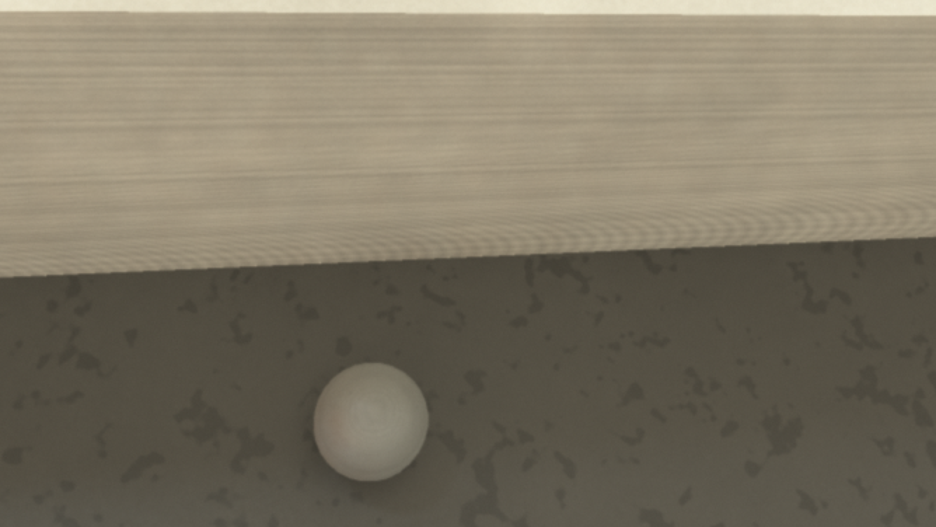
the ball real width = 24 millimeters
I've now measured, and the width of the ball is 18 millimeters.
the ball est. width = 18 millimeters
